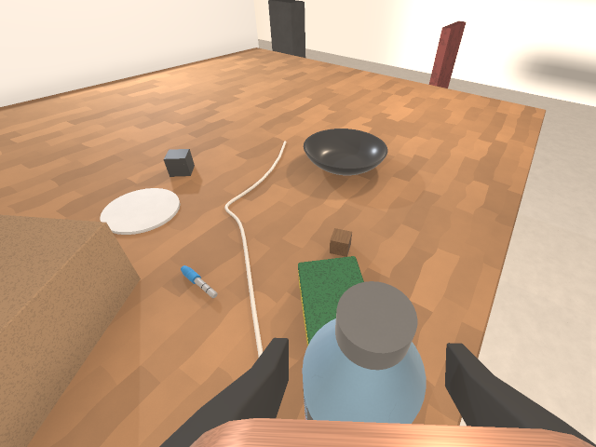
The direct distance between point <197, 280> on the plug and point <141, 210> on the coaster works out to 15.1 centimeters.
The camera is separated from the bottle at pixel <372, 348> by 10 centimeters.
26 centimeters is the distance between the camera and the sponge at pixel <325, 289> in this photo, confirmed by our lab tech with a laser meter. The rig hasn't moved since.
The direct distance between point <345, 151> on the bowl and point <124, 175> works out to 32.6 centimeters.
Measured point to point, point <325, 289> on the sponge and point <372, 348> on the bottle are 16.3 centimeters apart.
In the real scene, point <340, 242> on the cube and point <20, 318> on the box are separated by 24.1 centimeters, point to point.
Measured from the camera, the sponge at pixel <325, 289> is 26 centimeters away.
